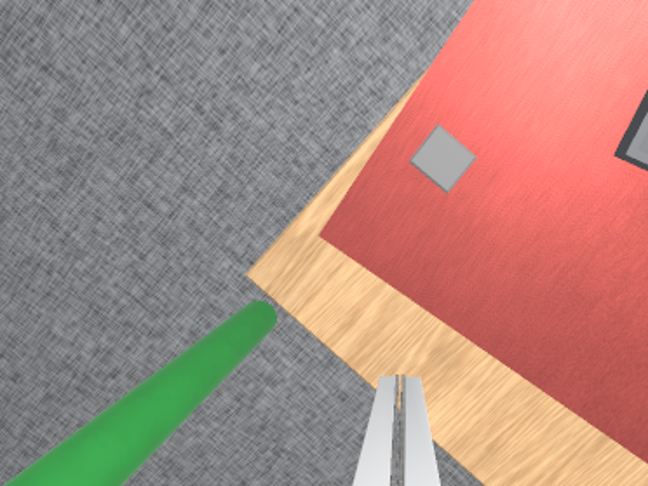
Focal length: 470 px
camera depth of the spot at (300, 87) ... 1.125 m.
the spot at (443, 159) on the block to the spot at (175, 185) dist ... 1.028 m.
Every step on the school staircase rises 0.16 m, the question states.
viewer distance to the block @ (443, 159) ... 0.284 m.
